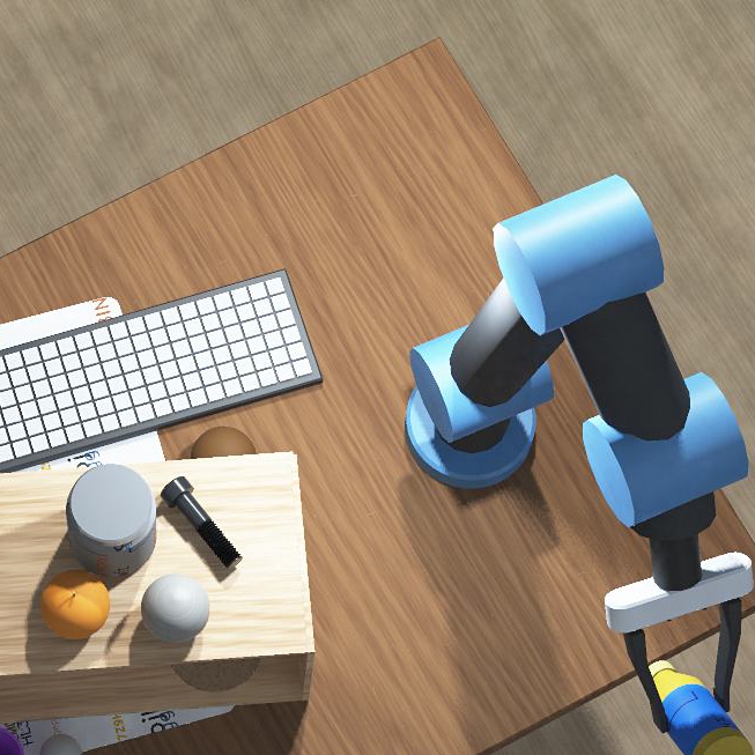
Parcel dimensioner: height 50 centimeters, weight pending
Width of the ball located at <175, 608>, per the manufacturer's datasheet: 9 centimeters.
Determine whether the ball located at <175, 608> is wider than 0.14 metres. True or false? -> False.
